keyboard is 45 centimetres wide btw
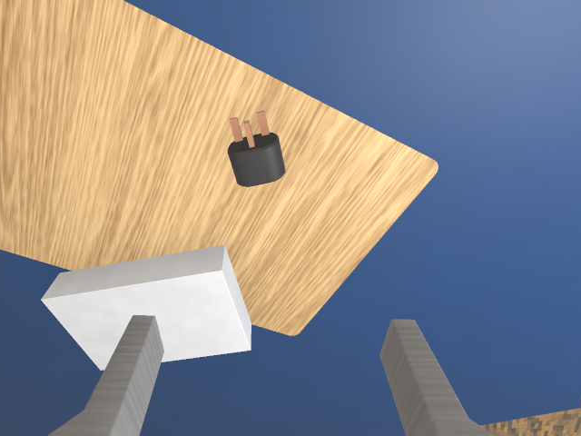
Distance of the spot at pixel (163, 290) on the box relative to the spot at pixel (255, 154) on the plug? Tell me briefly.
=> approx 16.3 centimetres
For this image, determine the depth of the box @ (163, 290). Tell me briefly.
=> About 30.5 centimetres from the camera.
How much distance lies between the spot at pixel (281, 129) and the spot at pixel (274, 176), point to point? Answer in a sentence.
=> They're about 4.3 centimetres apart.
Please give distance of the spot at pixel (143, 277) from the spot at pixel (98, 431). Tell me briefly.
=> Around 24.9 centimetres, point to point.
